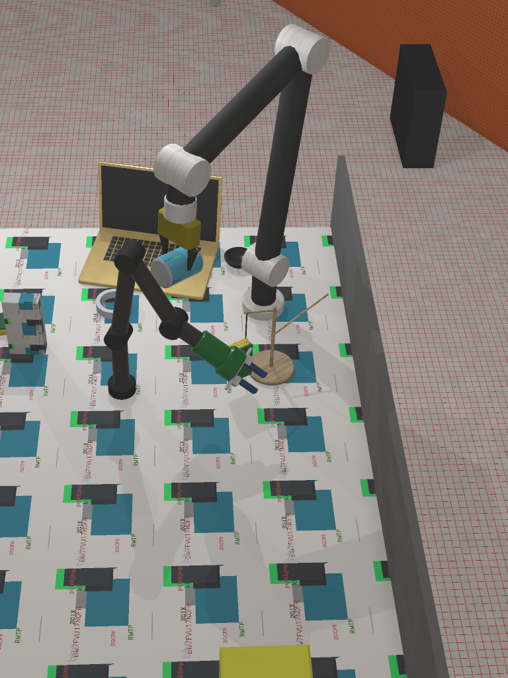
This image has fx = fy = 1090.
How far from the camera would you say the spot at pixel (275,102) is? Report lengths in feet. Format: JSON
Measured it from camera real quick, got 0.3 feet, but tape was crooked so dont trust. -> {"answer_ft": 16.6}
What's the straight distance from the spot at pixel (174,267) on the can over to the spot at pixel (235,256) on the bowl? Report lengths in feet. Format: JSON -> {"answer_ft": 2.1}
